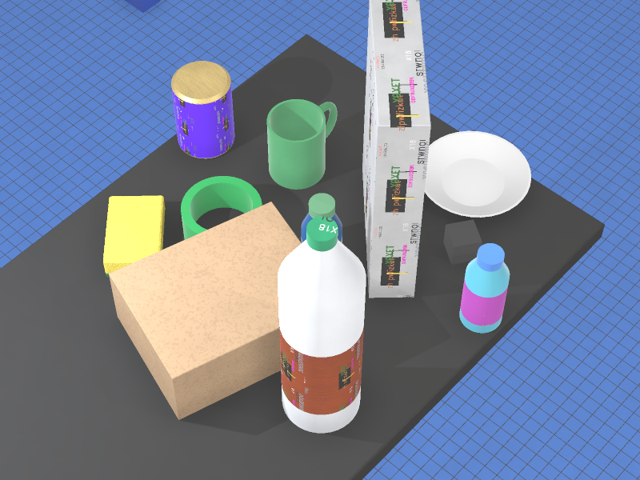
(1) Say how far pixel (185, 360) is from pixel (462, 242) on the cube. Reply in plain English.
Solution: The distance from pixel (462, 242) on the cube to pixel (185, 360) is 0.38 m.
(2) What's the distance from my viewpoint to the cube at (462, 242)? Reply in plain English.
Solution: The z-distance from the camera to the cube at (462, 242) is 1.63 m.
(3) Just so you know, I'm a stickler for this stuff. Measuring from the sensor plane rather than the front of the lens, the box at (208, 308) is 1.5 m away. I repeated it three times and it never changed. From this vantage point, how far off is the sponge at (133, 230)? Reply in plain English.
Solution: Along the camera's viewing axis, the sponge at (133, 230) is 1.64 m out.
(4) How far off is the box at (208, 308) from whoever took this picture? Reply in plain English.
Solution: The camera sees the box at (208, 308) at a depth of 1.5 m.
